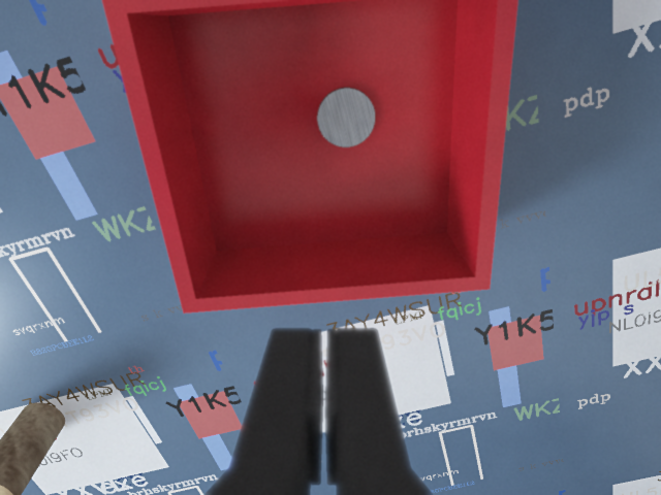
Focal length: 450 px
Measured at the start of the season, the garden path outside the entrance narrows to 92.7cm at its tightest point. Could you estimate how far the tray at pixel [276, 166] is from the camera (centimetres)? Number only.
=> 18.5
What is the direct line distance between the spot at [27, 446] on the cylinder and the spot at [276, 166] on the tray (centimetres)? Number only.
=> 18.3
